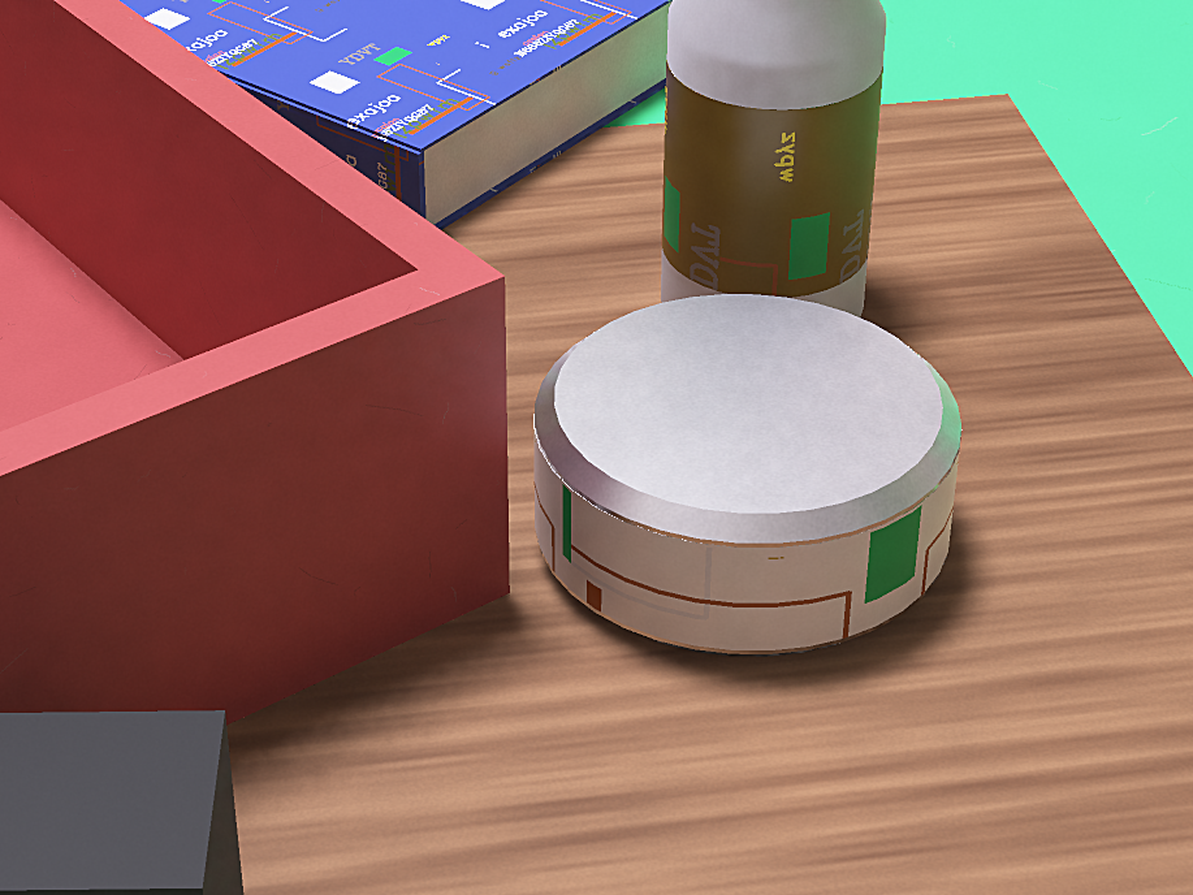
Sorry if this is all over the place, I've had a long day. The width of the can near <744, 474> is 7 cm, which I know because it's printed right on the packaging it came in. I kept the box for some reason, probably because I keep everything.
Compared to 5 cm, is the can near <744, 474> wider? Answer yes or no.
yes

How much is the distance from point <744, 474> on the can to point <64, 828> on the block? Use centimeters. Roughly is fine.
about 13 cm

